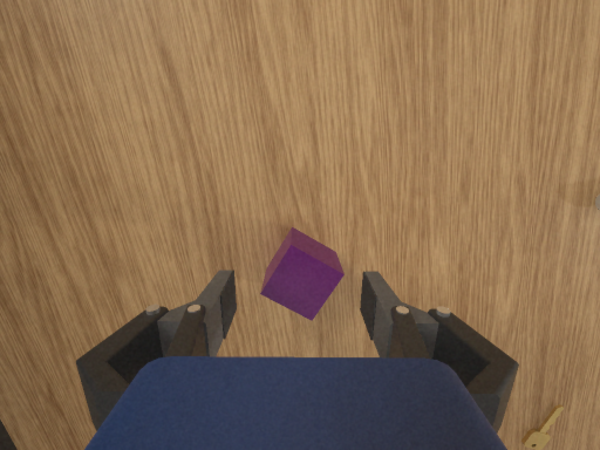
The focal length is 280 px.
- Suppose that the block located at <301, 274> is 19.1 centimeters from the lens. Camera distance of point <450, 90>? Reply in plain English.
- The depth is 20 centimeters.
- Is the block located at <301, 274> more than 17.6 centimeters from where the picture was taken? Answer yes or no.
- Yes
